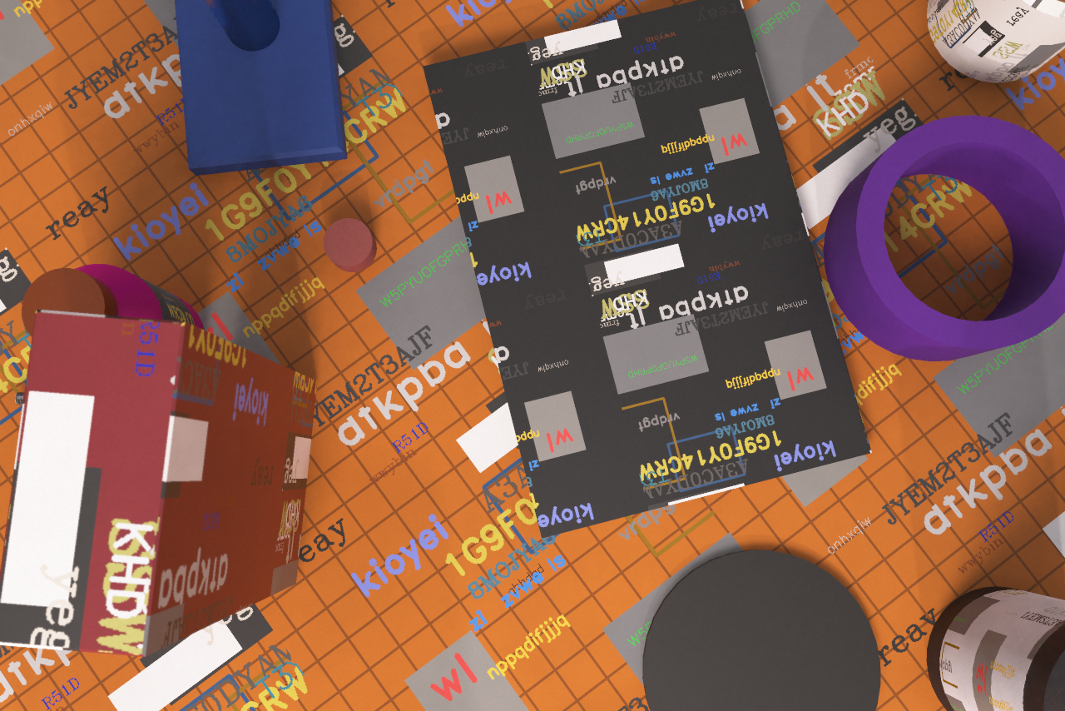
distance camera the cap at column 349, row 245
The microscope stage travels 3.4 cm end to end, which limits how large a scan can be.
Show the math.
Real size ≈ 2.1 cm
Edge pixels: (332, 261), (368, 229)
Apparent size = √((368 − 332)² + (261 − 229)²) = 48 px
Focal length ≈ 1060 px
Distance from the camera = focal length × real size ÷ apparent size = 1060 × 2.1 ÷ 48 = 46.4 cm
